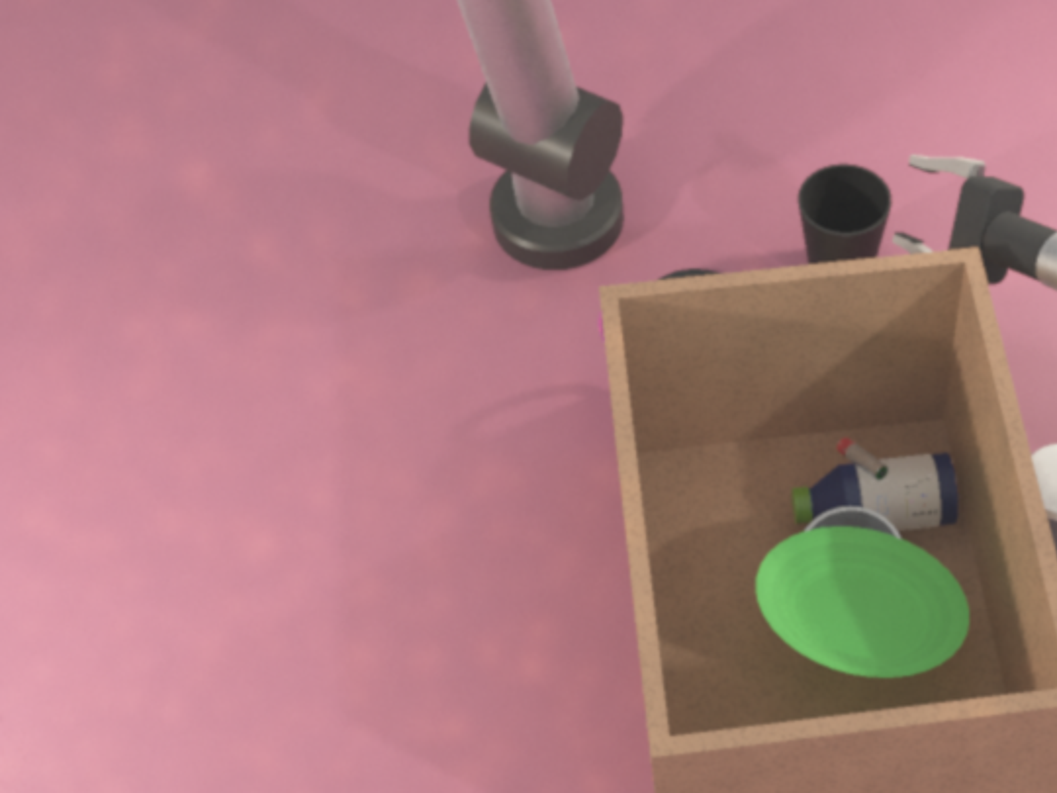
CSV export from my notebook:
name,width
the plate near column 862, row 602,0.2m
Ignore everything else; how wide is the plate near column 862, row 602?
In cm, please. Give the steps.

Actual span ~ 20.0 cm (as stated)
There's nothing to calculate: the width is 20.0 cm.
